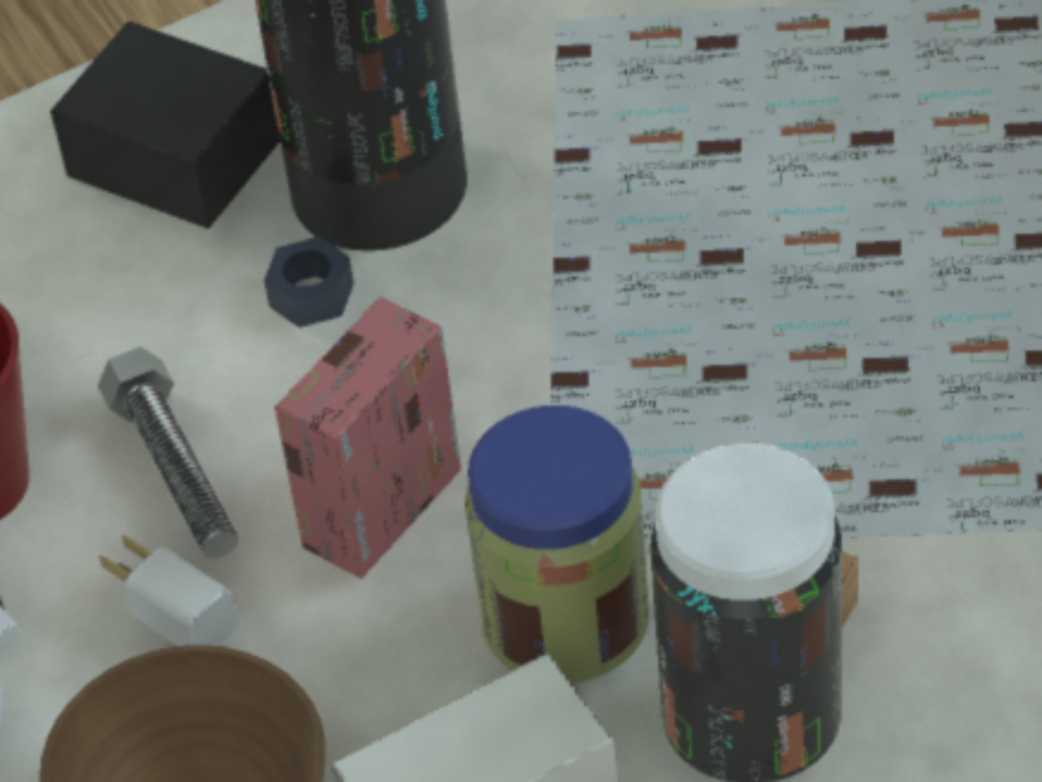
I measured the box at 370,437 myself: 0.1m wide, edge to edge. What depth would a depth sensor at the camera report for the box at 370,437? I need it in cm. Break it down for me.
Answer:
Physical span ≈ 10.0 cm (your figure)
Endpoints: (296, 517), (445, 353)
Span in the image = √((445 − 296)² + (517 − 353)²) = 222 px
Focal length ≈ 3450 px
Distance from the camera = focal length × physical span / span in the image = 3450 × 10.0 / 222 = 155.4 cm
